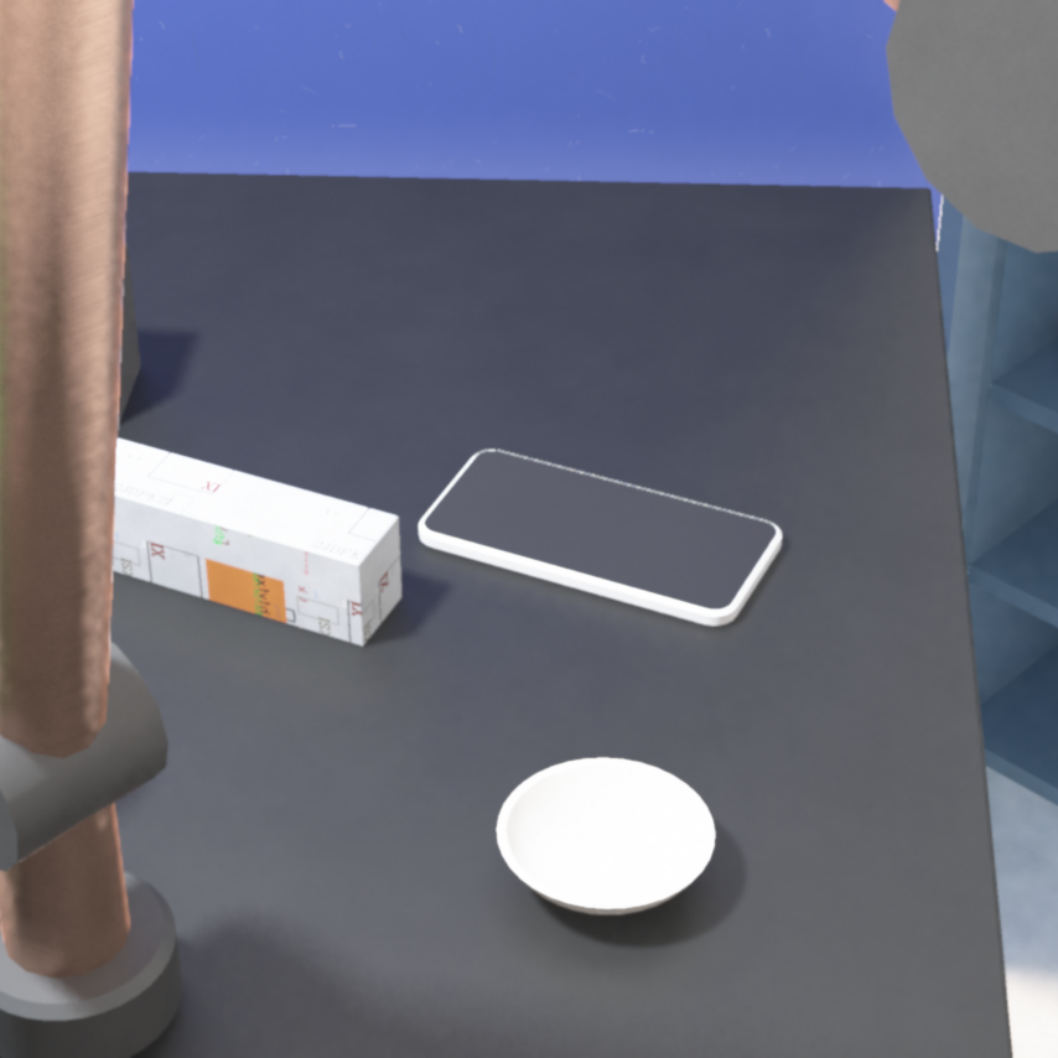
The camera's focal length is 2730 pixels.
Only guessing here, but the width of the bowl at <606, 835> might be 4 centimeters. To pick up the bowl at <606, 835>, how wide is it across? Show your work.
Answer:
Distance: about 102.2 cm
Endpoints: (498, 836), (712, 836)
Apparent span = 712 - 498 = 214 px
Real span = distance * apparent span / focal length = 102.2 * 214 / 2730 = 8.0 cm
